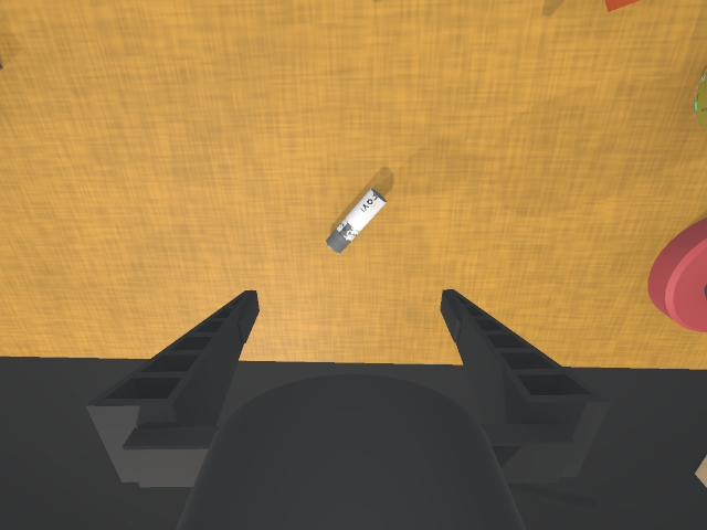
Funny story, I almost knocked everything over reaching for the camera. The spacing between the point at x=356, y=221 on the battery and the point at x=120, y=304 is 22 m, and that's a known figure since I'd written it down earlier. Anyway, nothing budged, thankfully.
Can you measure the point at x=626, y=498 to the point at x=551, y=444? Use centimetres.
I'd say 212.9 cm.
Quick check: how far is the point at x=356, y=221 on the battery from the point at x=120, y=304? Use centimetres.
22 m can't be right. It looks like about 21.7 cm.
